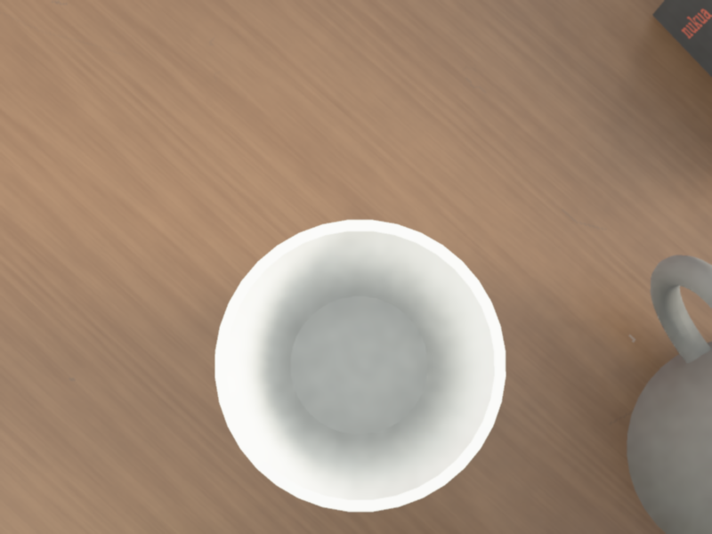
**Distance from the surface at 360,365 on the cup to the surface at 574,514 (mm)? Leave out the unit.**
97

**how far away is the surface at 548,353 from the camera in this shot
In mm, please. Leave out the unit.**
429

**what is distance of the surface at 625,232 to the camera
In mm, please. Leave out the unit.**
433

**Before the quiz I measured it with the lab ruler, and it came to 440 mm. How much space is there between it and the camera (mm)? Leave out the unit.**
440

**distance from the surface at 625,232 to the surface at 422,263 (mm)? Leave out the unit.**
124

